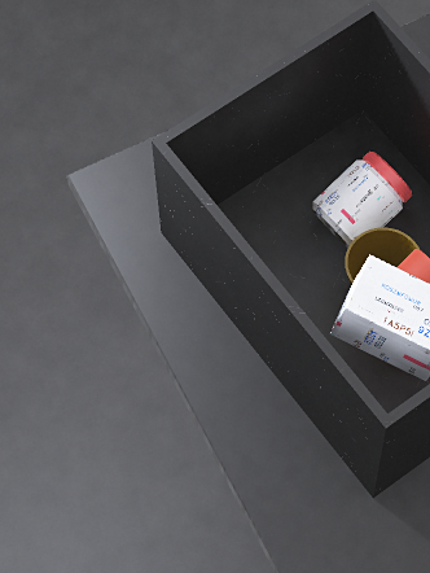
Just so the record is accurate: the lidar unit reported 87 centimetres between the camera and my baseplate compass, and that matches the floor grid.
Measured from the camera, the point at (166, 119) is 319 centimetres away.
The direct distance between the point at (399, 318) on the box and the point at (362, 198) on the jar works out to 23 centimetres.
